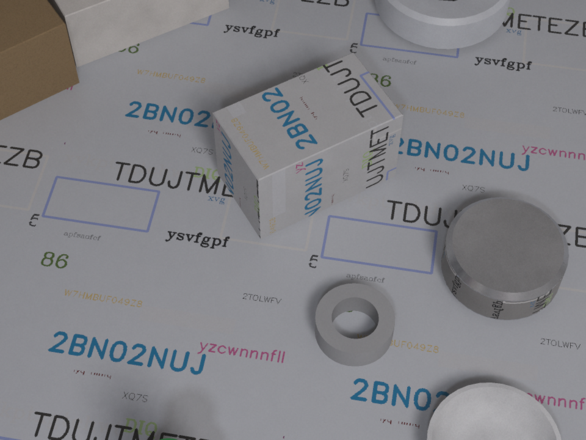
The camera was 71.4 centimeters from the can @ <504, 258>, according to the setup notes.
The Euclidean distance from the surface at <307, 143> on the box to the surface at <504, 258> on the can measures 14.7 centimeters.
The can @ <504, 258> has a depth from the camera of 71.4 centimeters.
